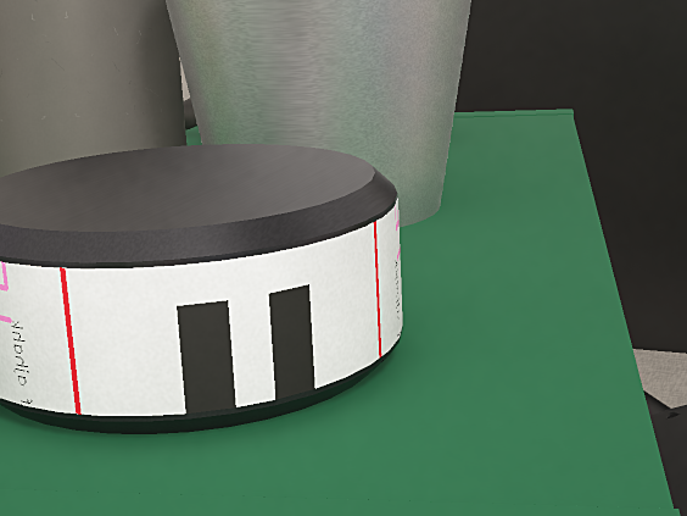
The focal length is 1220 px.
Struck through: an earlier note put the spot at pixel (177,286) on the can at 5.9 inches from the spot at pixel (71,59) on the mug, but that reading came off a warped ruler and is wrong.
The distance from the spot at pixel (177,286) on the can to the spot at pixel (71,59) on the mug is 7.3 inches.
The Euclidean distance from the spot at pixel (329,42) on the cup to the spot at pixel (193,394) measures 5.2 inches.
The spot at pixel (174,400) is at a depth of 7.7 inches.
